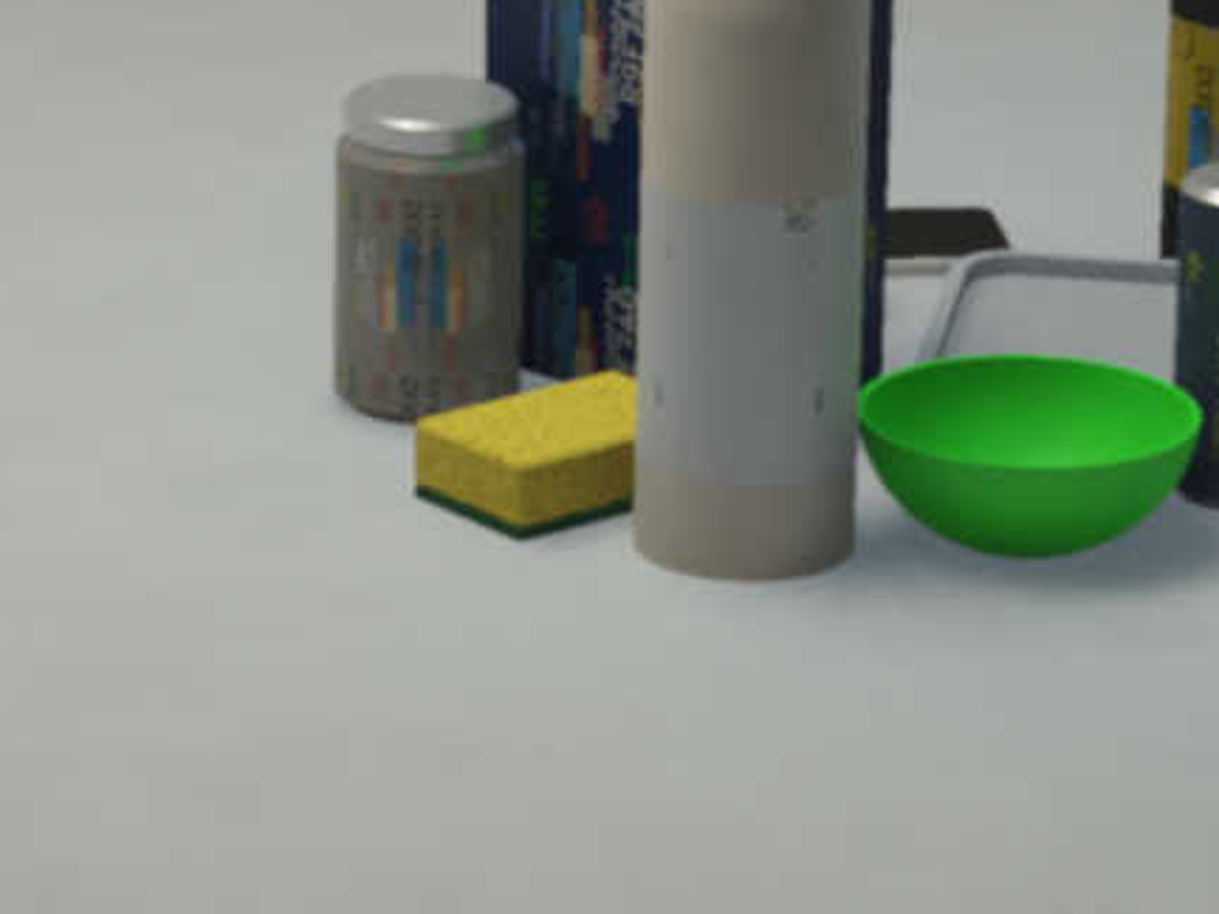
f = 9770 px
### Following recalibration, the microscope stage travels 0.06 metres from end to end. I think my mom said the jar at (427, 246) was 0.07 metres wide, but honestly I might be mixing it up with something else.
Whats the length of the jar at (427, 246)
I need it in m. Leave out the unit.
0.14

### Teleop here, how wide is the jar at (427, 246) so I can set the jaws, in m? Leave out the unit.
0.08

